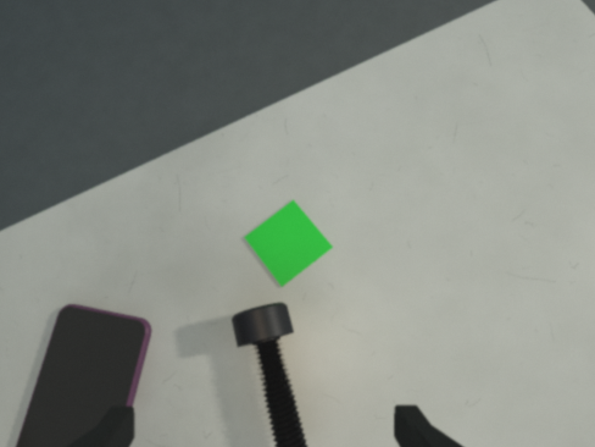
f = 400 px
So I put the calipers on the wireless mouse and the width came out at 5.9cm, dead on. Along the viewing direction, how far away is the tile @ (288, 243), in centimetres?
29.3 cm
